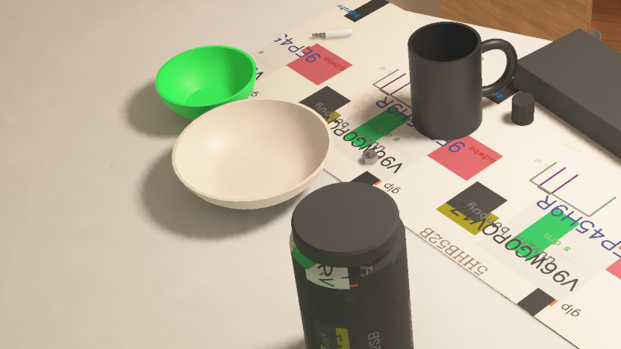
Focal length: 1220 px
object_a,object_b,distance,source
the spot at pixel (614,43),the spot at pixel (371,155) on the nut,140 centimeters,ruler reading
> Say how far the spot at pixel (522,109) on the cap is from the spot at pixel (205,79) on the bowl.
Straight line: 28 centimeters.
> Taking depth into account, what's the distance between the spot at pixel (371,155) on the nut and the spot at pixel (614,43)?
The stated value is 140 centimeters.
